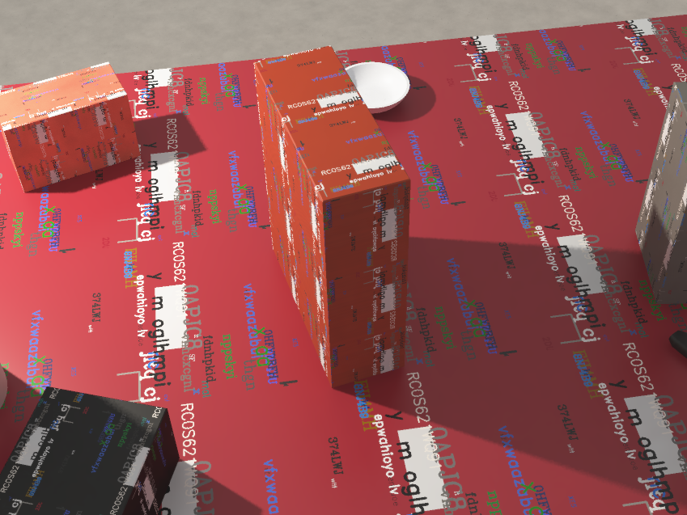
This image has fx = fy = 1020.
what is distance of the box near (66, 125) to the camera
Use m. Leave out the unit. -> 0.959
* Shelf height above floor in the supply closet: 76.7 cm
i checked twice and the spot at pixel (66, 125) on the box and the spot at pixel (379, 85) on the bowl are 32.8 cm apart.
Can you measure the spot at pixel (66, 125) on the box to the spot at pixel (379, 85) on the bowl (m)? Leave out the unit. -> 0.328
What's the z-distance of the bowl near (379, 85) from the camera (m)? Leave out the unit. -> 1.086
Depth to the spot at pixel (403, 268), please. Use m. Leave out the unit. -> 0.746
